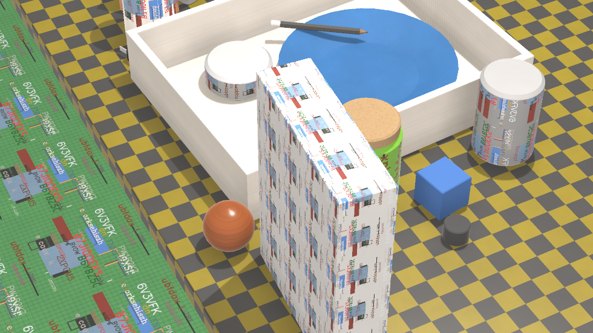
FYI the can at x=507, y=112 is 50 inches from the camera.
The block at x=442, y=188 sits 49 inches from the camera.
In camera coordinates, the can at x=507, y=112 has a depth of 50 inches.
